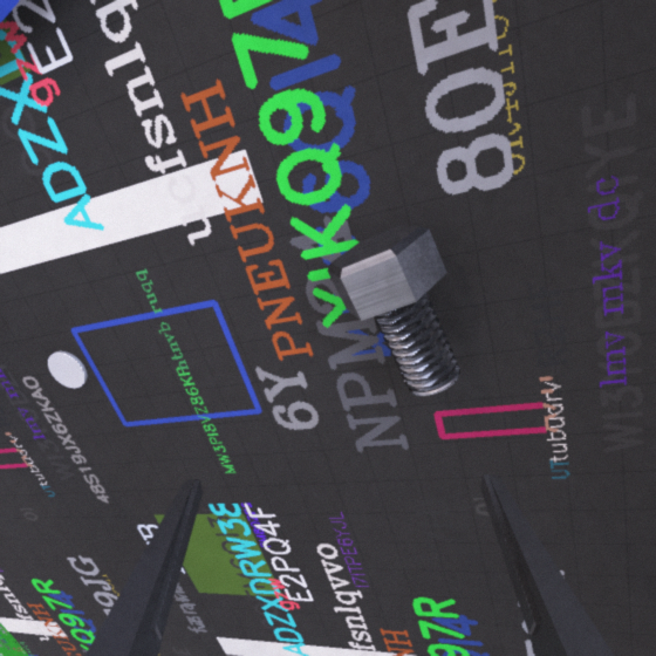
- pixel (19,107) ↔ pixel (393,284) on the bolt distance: 15.6cm
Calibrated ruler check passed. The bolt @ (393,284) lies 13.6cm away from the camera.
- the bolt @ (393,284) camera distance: 13.6cm
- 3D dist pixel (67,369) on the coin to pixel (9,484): 12.3cm
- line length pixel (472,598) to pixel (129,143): 26cm
